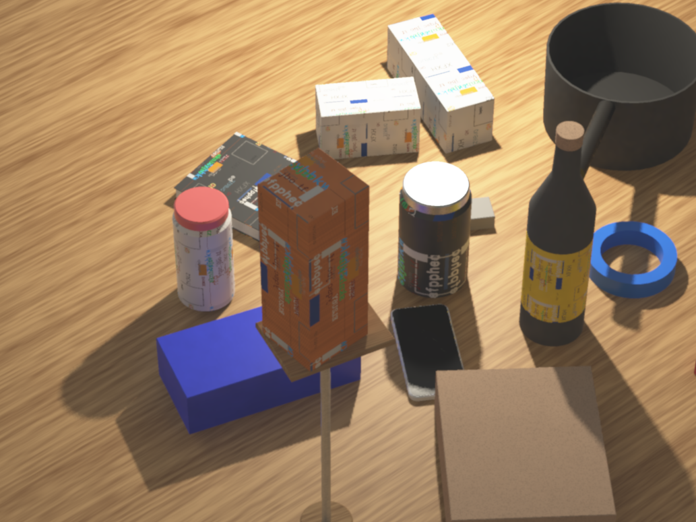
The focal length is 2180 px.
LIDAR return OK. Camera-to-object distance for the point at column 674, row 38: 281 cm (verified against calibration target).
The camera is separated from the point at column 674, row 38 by 281 cm.
